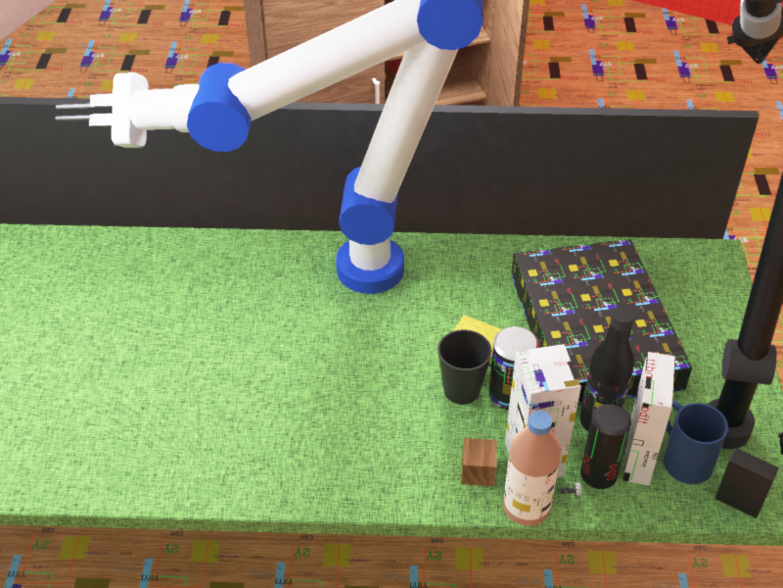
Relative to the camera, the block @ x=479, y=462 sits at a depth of 5 ft.
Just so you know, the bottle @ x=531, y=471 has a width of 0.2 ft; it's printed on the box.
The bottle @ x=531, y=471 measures 0.2 ft across.
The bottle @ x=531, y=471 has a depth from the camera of 4.4 ft.
